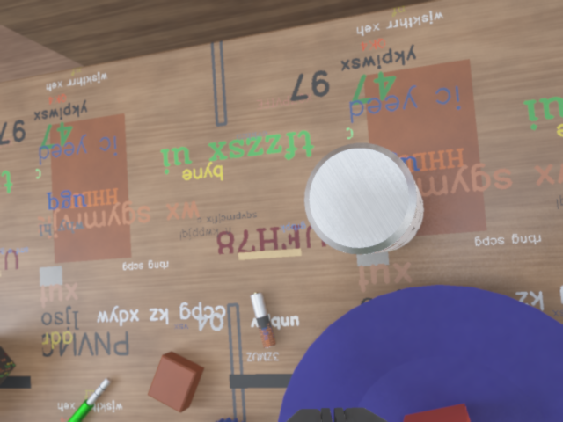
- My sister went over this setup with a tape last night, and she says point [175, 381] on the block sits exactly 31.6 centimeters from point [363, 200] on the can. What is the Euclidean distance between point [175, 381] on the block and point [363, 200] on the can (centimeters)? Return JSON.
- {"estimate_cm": 31.6}
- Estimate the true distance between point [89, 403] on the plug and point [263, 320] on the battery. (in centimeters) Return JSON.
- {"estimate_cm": 23.6}
